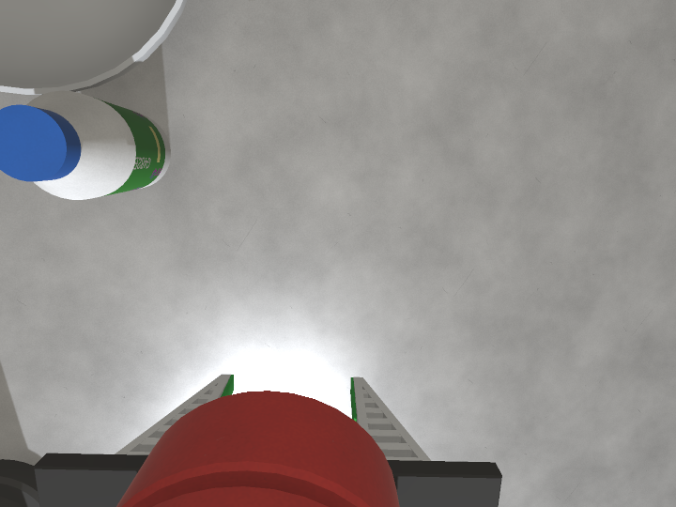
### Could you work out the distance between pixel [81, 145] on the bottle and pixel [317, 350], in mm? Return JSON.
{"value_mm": 223}

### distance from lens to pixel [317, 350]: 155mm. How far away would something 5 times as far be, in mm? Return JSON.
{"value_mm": 775}

